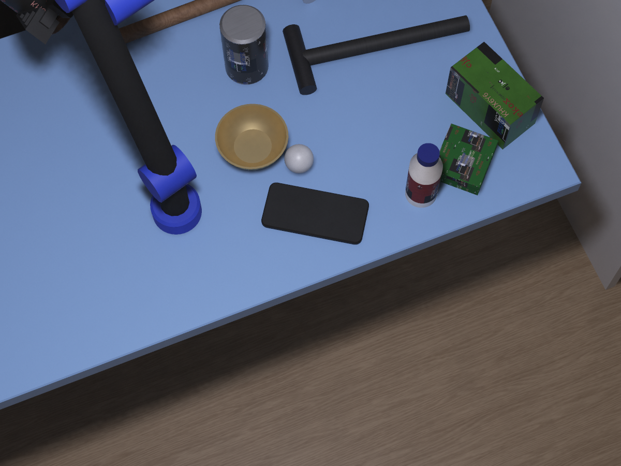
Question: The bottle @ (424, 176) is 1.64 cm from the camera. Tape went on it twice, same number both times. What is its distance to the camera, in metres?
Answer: 1.64 cm can't be right. It looks like about 1.64m.

